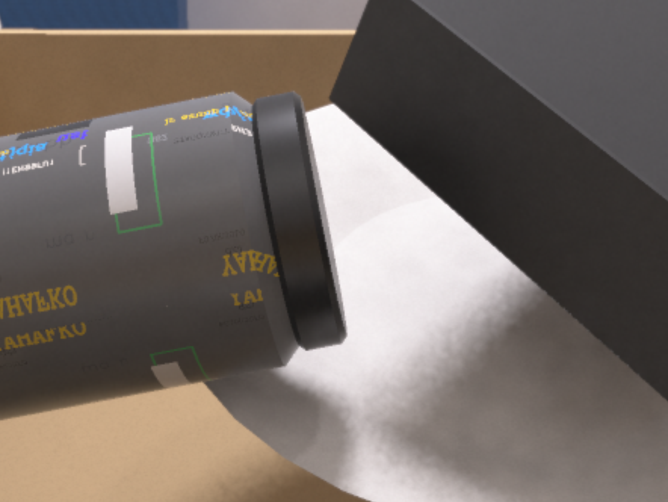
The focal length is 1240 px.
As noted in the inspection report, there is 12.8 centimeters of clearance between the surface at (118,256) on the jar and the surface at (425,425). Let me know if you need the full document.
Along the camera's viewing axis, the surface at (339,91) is 40.5 centimeters out.
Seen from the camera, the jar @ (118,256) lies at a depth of 33.9 centimeters.
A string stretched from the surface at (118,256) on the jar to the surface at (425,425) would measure 12.8 centimeters.
